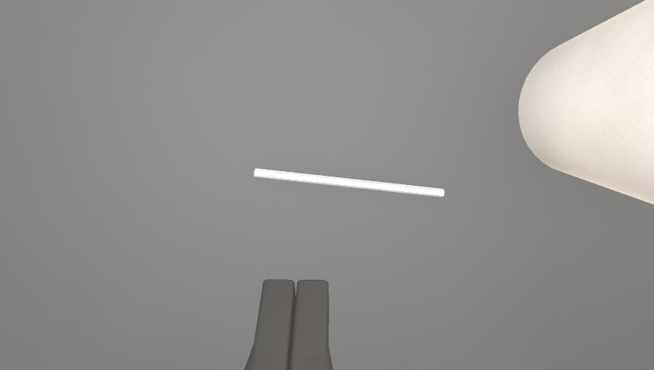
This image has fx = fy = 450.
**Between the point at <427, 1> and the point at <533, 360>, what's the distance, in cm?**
about 14.3 centimetres

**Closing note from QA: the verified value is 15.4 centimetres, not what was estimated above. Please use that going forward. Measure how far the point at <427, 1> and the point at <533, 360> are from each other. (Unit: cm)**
15.4 centimetres

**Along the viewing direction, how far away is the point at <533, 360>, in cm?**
about 19 centimetres

